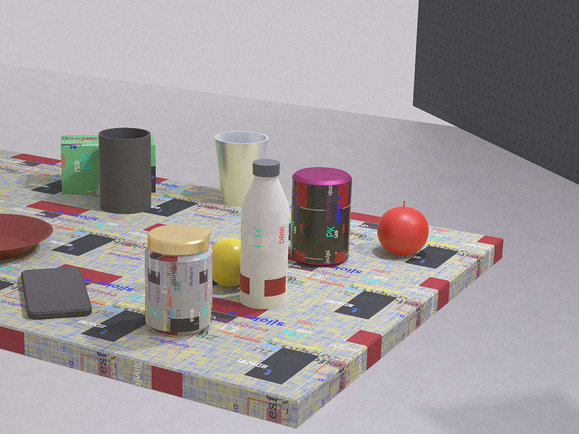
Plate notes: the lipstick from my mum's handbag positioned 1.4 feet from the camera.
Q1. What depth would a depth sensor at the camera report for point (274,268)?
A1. 4.5 feet.

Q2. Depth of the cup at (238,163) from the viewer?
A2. 5.7 feet.

